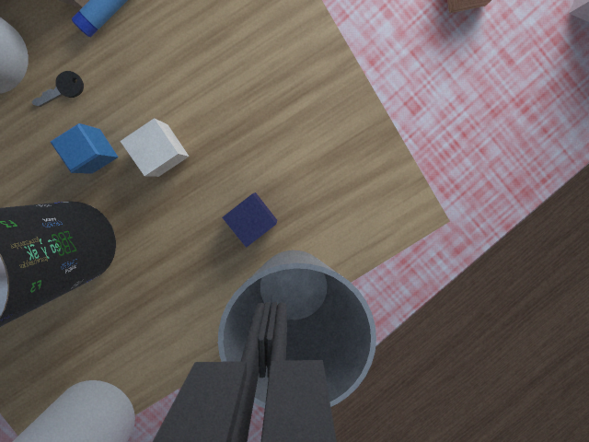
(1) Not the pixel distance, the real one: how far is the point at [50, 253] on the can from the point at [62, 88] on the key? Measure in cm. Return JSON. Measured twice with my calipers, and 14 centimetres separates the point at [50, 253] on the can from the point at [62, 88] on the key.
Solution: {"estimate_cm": 14}
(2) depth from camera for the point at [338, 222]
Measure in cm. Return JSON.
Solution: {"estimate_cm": 29.2}
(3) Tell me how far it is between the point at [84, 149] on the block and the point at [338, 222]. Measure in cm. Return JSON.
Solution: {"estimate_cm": 19.4}
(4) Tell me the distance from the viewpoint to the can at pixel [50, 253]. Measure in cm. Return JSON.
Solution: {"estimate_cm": 20.6}
